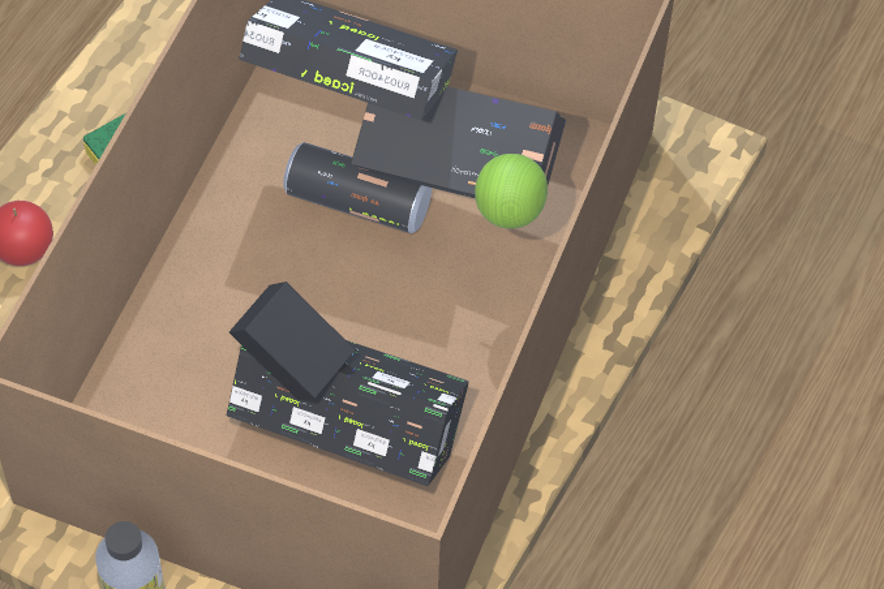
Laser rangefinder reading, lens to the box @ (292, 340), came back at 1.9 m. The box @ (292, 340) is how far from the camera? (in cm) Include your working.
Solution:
Depth = 190.0 cm (given)
Answer: 190.0 cm
